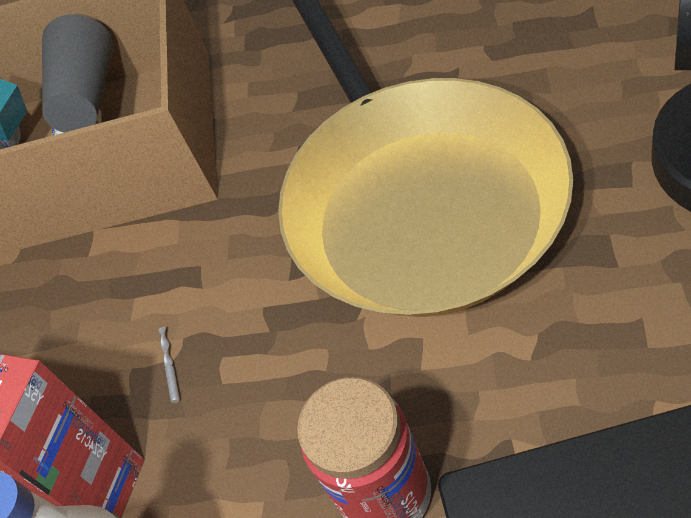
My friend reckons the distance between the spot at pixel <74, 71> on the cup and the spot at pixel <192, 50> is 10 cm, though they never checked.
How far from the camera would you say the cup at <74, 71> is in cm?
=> 83.8 cm.
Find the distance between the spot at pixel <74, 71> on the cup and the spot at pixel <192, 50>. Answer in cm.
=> That's roughly 11.5 cm.
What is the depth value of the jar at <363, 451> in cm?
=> It's 54.1 cm away.
